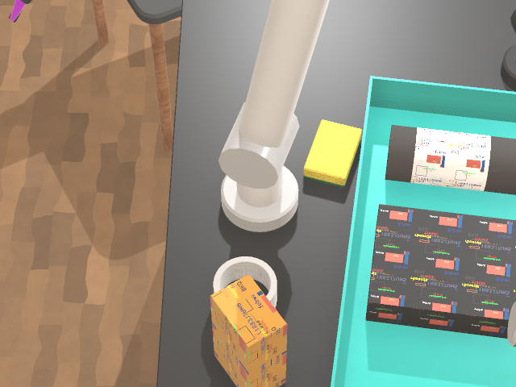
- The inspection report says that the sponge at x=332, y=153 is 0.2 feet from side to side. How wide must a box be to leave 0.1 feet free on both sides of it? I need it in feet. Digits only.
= 0.4
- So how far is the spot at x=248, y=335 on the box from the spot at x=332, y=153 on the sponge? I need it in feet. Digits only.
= 1.3
